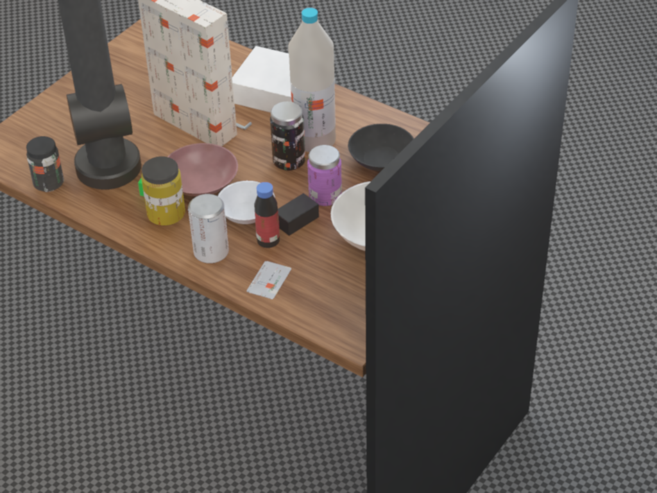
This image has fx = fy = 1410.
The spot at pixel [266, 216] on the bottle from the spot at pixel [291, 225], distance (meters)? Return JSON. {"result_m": 0.08}
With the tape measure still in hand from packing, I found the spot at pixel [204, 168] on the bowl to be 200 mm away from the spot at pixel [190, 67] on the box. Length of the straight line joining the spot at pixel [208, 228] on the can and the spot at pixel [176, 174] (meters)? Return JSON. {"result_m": 0.14}
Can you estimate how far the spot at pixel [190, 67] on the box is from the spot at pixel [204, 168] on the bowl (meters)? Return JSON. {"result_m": 0.2}
